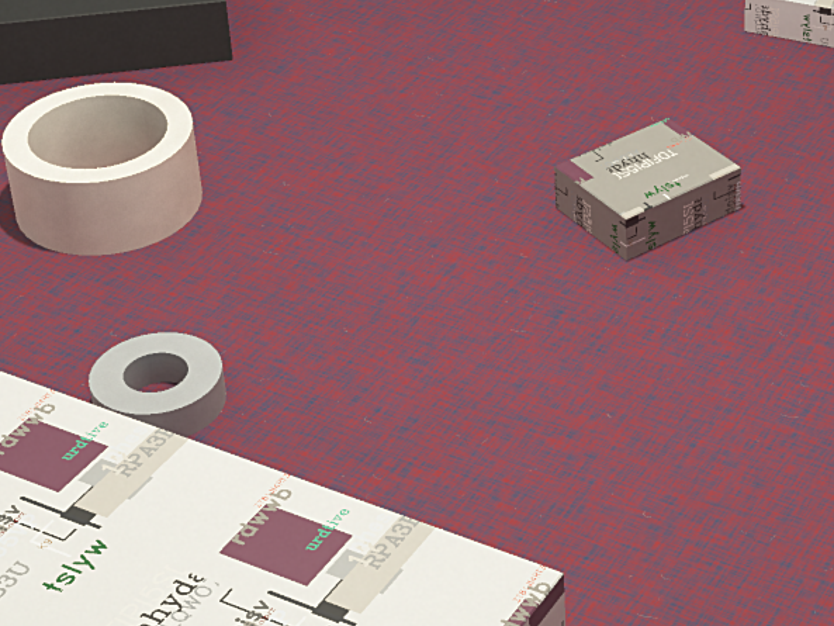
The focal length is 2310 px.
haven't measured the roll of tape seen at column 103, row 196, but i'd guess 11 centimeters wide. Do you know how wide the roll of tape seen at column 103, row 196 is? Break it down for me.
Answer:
Depth ≈ 126.7 cm
Opposite edges: (10, 182), (195, 155)
Span in pixels = sqrt((195 - 10)^2 + (182 - 155)^2) = 187 px
True span = depth * span in pixels / focal length = 126.7 * 187 / 2310 = 10.3 cm
